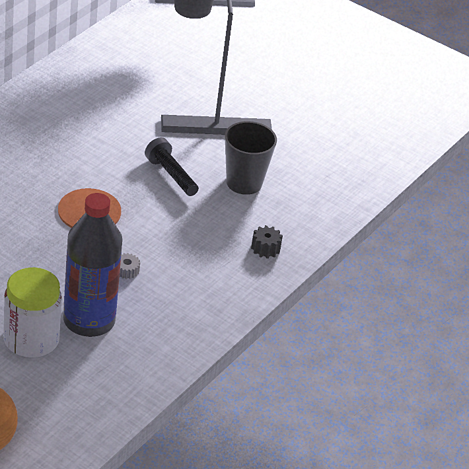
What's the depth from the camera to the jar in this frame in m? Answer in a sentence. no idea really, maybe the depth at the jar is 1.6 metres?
The camera sees the jar at a depth of 1.98 metres.
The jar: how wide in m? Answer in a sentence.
The span of the jar from edge to edge is 0.07 metres.
